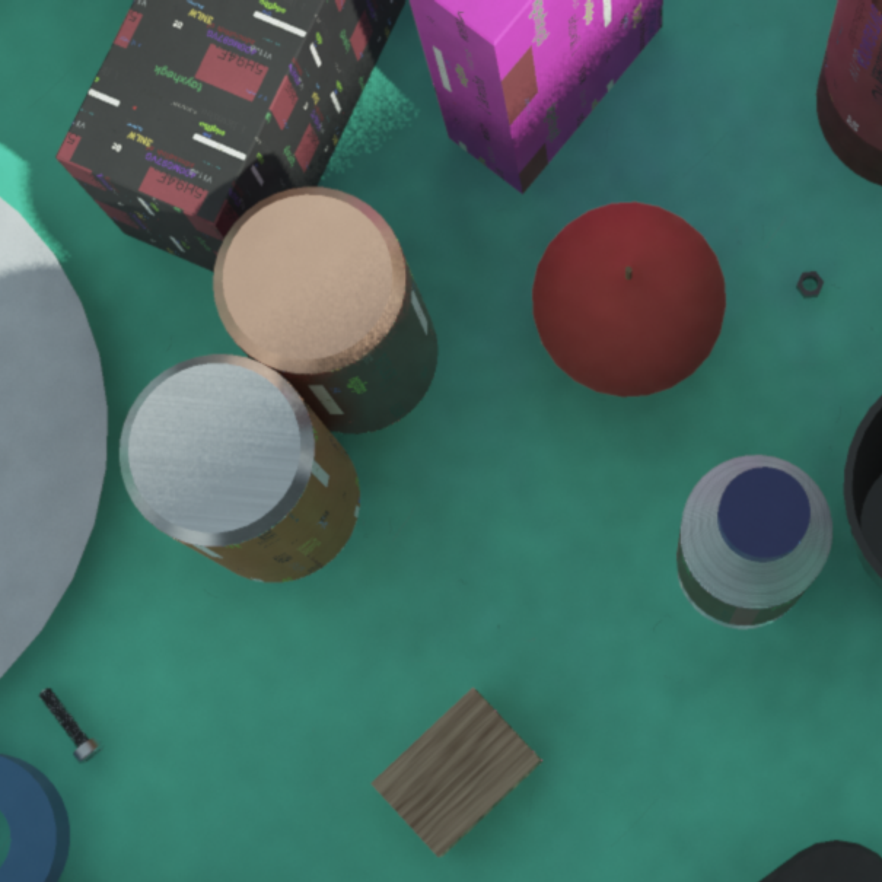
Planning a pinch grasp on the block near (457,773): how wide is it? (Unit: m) Approximately 0.052 m
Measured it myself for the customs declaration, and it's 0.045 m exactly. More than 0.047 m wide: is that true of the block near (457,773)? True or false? False
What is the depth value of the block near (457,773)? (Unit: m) Approximately 0.652 m
